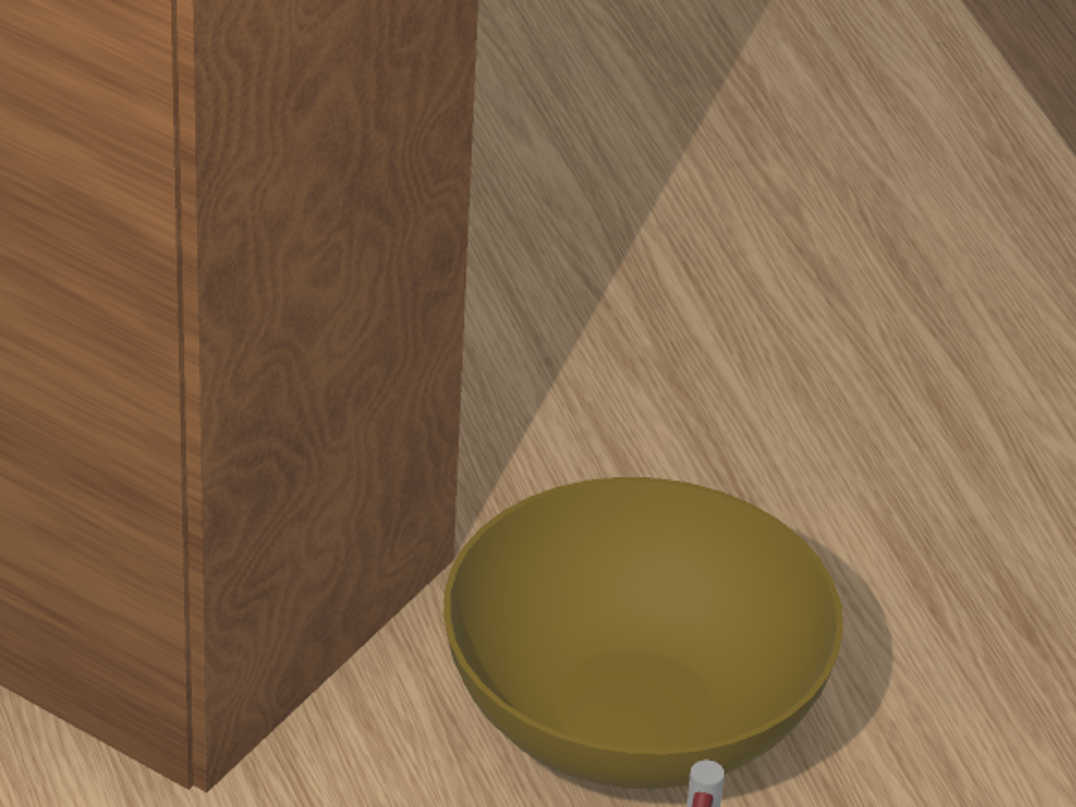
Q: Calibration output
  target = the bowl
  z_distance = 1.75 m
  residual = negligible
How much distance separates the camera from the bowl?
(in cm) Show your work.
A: Distance = 175.0 cm (given)
There's nothing to calculate: the depth is 175.0 cm.
